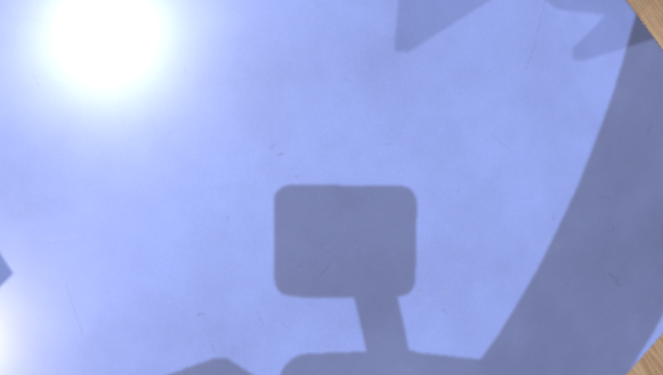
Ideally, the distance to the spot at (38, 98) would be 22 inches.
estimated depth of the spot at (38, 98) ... 10.7 inches.
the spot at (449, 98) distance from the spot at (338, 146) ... 2.1 inches.
